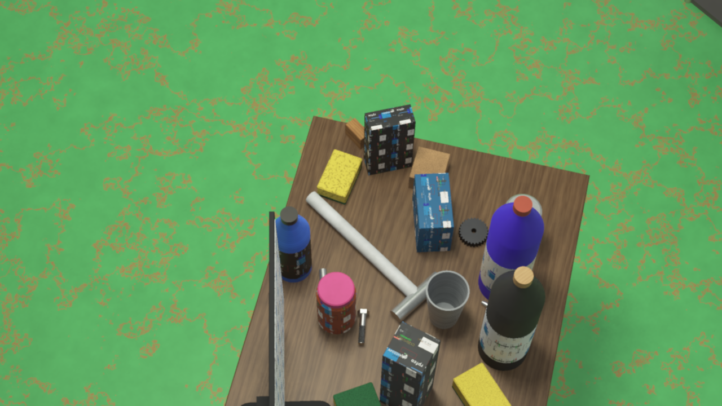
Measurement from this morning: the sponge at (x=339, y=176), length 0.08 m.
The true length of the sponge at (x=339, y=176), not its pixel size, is 0.08 m.
